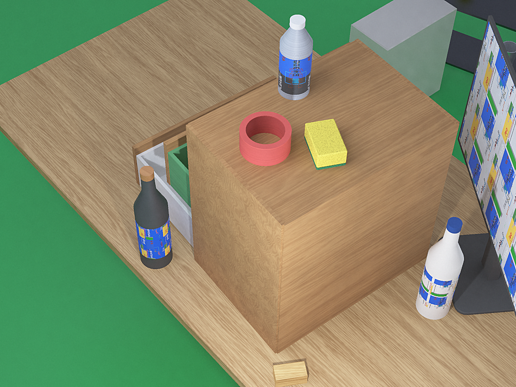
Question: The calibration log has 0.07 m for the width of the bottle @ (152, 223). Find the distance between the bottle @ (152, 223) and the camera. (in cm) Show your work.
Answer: Real span = 7.0 cm (given)
Edges: (135, 219), (168, 215)
Span in the image = √((168 - 135)² + (219 - 215)²) = 33 px
Focal length ≈ 950 px
Distance = focal length × real span / span in the image = 950 × 7.0 / 33 = 201.5 cm
